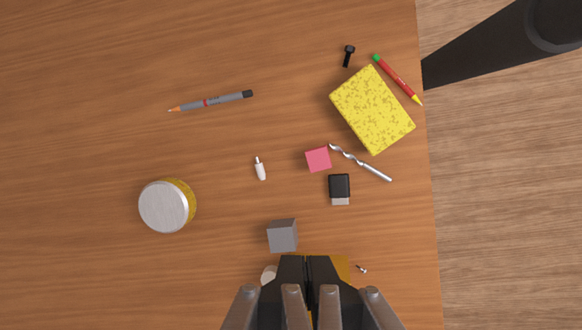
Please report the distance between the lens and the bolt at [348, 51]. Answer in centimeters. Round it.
39 centimetres
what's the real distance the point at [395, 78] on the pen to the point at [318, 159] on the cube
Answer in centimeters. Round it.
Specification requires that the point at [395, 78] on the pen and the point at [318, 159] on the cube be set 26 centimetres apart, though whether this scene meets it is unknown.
15 centimetres
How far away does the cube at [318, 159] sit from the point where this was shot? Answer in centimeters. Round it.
40 centimetres
